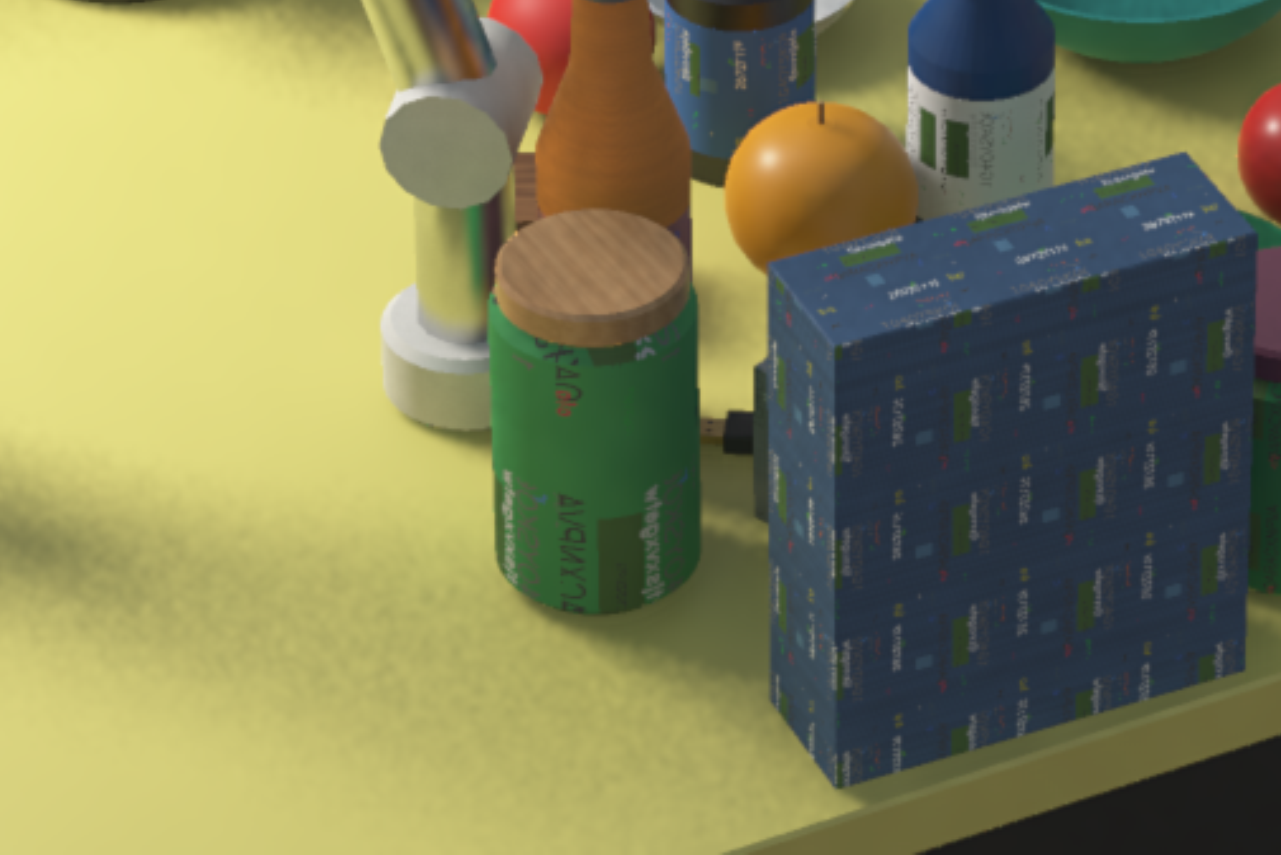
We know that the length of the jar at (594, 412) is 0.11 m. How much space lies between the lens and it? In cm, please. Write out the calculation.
Physical size = 11.0 cm (your figure)
Edges: (589, 211), (601, 612)
Size in pixels = sqrt((601 - 589)**2 + (612 - 211)**2) = 401 px
Focal length ~ 8640 px
Depth = focal length * physical size / size in pixels = 8640 * 11.0 / 401 = 237.0 cm
